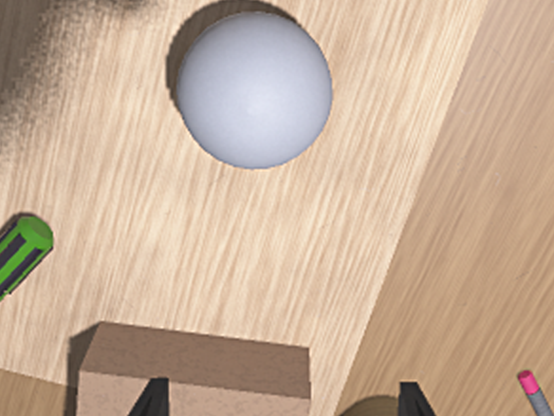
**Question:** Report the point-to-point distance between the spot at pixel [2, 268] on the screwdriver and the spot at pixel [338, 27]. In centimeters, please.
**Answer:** 20.4 cm

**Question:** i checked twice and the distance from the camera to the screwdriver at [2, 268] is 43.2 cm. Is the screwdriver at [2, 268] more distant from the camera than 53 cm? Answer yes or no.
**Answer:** no

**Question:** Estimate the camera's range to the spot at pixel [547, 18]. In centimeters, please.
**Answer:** 40.8 cm

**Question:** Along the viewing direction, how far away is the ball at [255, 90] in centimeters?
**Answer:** 35.1 cm

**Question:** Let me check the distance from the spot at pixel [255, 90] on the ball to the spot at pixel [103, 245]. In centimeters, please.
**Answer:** 14.5 cm

